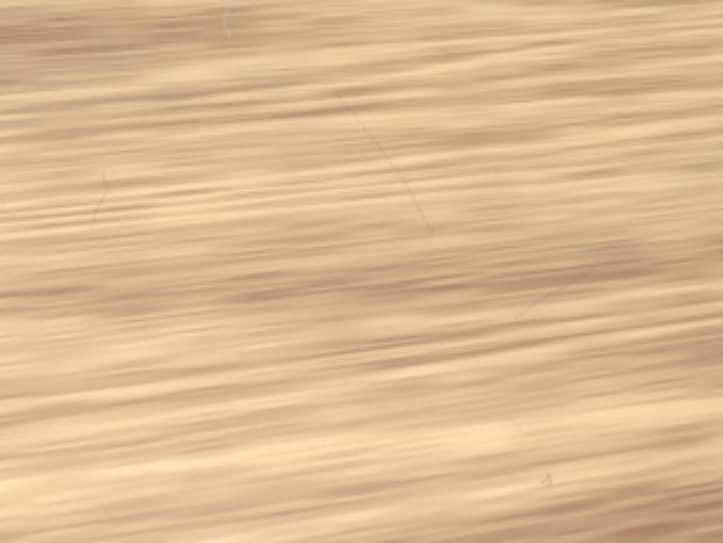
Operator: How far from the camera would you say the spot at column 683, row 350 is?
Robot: 23 cm
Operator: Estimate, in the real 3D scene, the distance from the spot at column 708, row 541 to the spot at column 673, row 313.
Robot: 5 cm
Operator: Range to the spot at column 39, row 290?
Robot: 23 cm
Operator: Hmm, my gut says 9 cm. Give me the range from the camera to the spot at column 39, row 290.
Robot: 23 cm
